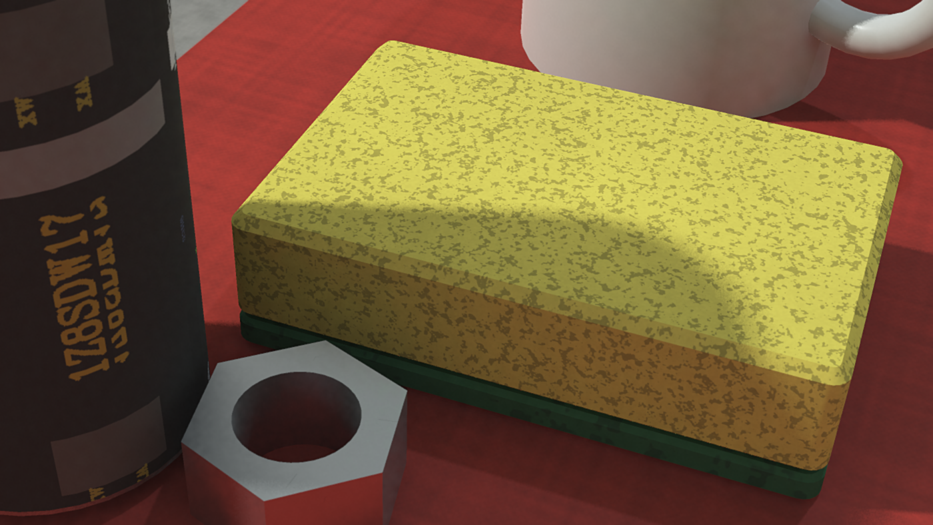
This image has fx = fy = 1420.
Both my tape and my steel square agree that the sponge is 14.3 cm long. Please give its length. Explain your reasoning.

Physical size = 14.3 cm, as given
Answer: 14.3 cm
